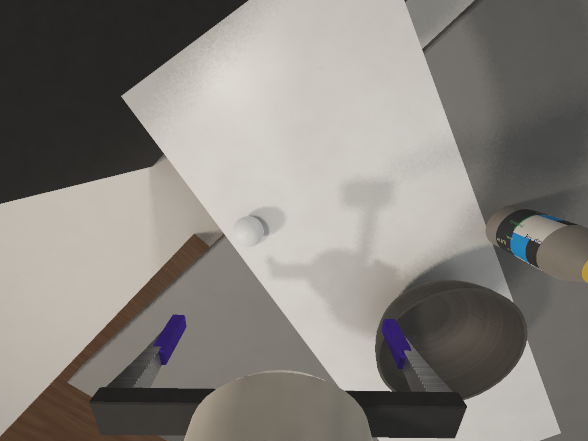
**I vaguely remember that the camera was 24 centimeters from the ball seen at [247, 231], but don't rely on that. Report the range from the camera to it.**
I'd say 24.1 centimeters.

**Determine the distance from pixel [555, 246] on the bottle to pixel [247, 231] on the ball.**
It comes to 25.6 centimeters.

